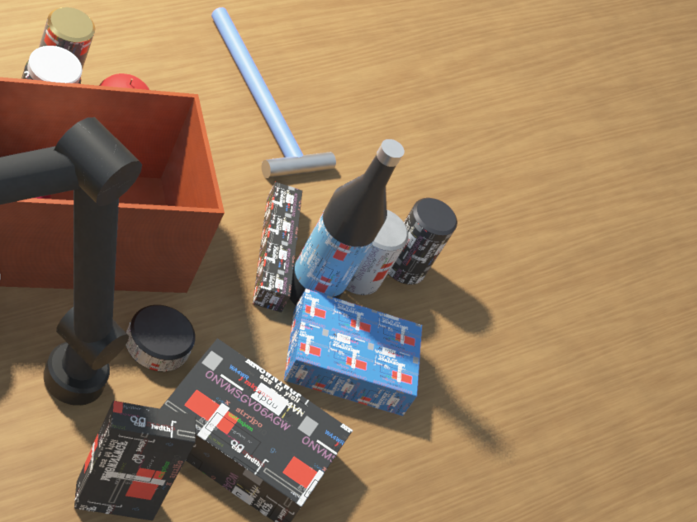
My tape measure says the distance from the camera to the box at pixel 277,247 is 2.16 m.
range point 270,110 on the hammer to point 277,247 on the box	0.27 m
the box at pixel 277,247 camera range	2.16 m
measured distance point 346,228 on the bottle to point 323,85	0.48 m
